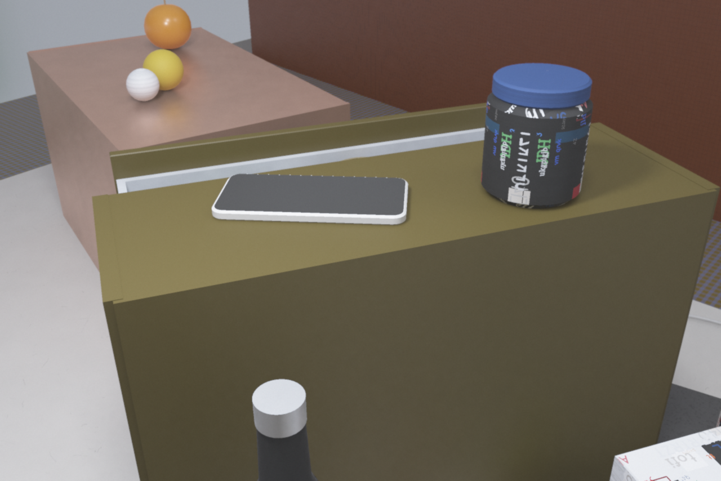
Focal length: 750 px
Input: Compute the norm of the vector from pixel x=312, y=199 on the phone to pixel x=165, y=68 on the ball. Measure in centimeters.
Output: approx. 45.3 centimeters
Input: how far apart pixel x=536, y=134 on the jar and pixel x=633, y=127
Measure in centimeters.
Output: approx. 311.7 centimeters
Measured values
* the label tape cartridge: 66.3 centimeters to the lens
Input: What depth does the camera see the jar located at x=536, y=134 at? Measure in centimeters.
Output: approx. 55.6 centimeters
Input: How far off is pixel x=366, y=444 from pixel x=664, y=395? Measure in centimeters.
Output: approx. 30.8 centimeters
